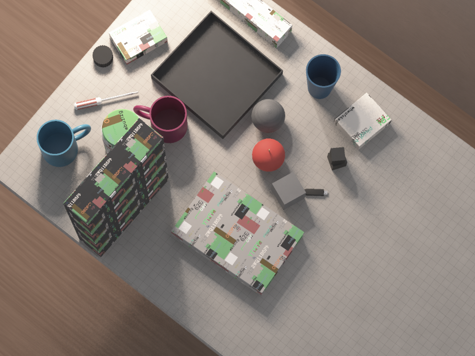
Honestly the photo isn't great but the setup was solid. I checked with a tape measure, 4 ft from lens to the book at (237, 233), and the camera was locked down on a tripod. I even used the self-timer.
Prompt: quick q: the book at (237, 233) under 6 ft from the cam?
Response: yes

